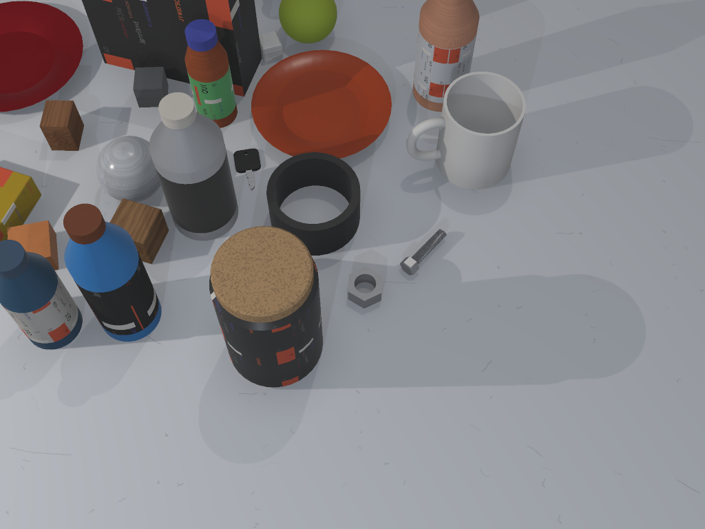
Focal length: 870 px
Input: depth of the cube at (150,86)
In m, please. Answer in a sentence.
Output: The range from the camera to the cube at (150,86) is 0.927 meters.
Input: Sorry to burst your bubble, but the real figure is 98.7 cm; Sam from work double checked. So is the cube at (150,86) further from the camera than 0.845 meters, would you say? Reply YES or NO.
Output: YES
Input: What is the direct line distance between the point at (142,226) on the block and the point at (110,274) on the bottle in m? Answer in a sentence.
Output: The straight-line distance between the point at (142,226) on the block and the point at (110,274) on the bottle is 0.135 meters.
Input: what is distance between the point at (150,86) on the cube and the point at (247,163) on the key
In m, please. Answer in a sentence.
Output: A straight line from the point at (150,86) on the cube to the point at (247,163) on the key would be 0.145 meters long.
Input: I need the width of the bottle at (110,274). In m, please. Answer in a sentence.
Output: In reality, the bottle at (110,274) is 0.06 meters wide.
